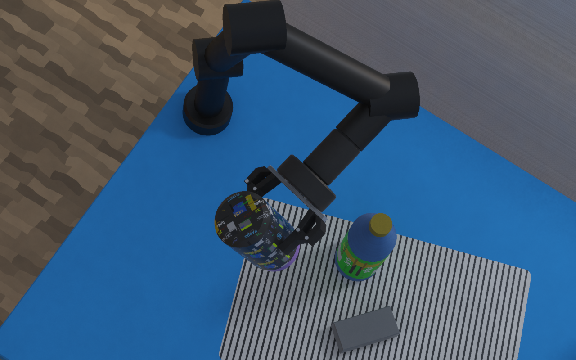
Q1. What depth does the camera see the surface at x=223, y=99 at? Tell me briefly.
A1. 1.7 m, roughly.

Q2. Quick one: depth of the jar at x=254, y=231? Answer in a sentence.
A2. The depth is 1.34 m.

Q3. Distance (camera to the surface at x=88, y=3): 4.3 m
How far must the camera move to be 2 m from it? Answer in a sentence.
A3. That comes to 2.3 m.

